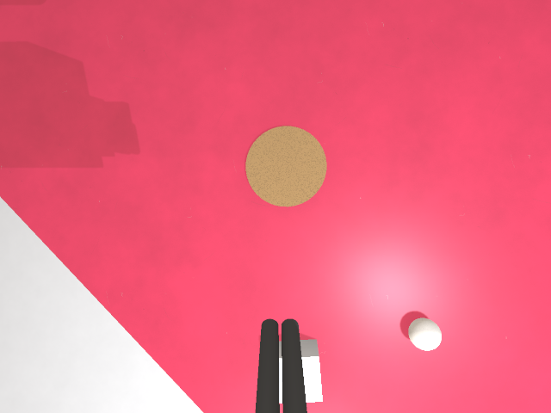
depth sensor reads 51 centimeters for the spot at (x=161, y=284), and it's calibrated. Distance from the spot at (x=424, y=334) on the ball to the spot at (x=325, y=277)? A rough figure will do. 15 centimeters
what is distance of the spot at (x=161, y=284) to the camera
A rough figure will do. 51 centimeters
